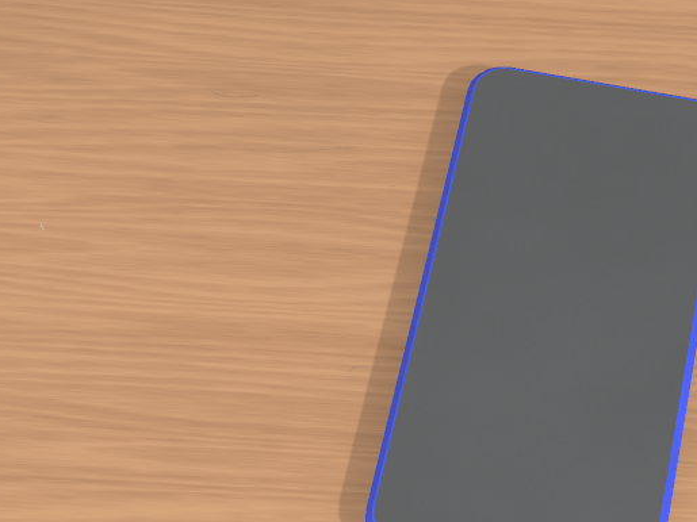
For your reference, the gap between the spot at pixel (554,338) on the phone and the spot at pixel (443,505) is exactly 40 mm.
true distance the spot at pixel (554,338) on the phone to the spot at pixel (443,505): 40 mm
